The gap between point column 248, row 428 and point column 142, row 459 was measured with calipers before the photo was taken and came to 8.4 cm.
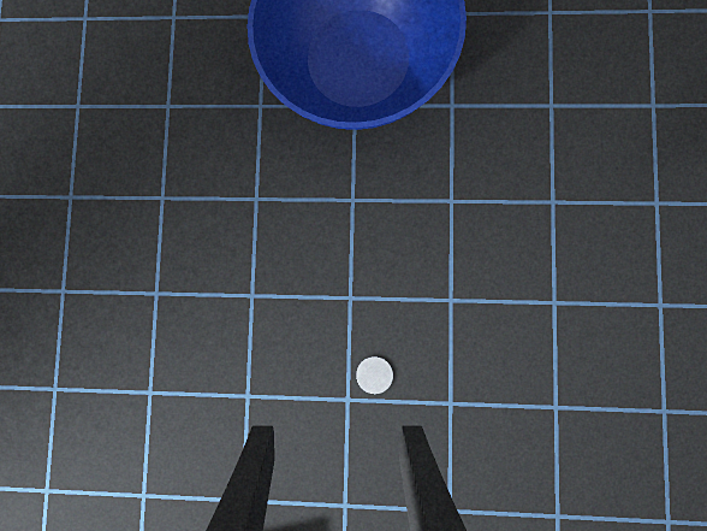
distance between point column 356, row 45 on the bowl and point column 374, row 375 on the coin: 25.6 cm
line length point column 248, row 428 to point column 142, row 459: 8.4 cm
